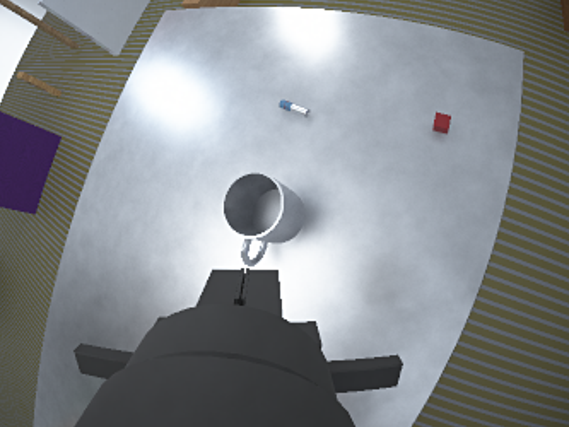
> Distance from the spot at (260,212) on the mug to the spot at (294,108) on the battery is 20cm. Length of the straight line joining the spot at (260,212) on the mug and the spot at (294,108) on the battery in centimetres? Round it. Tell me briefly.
The answer is 20cm.
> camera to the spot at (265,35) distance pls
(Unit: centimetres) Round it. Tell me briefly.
It's 64cm away.
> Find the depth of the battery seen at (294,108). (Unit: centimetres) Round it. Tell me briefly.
57cm.
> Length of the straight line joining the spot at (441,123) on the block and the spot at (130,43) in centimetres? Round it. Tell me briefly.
I get 268cm.
